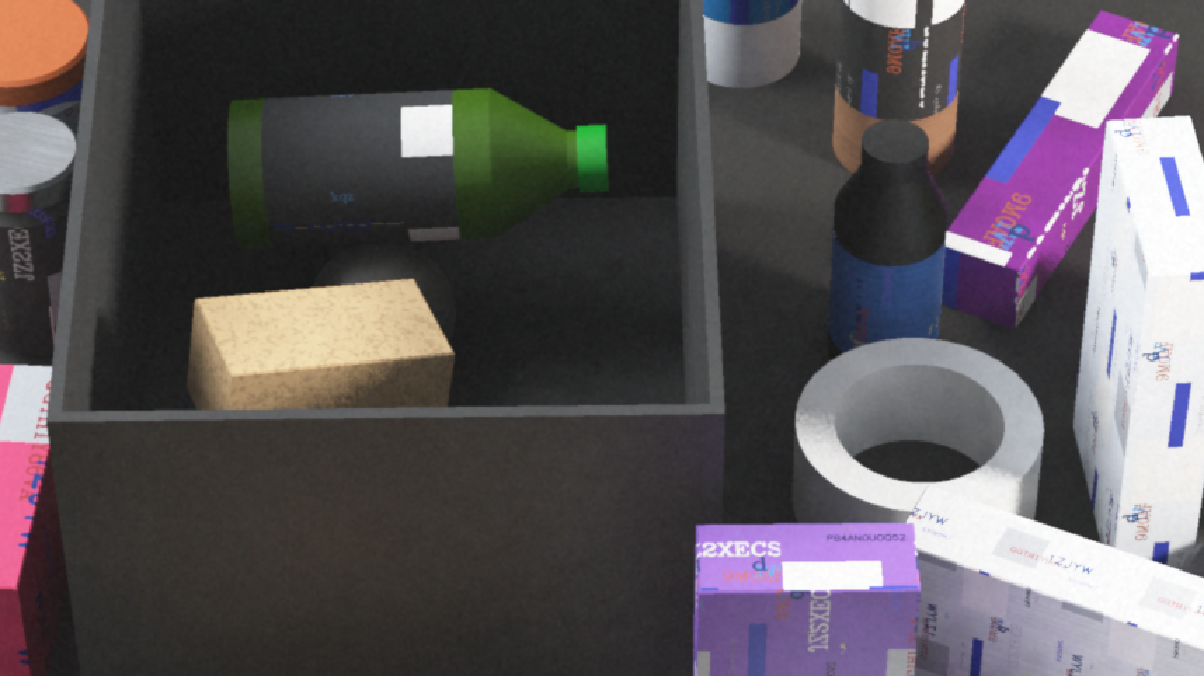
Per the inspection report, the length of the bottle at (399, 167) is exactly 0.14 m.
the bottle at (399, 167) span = 0.14 m.
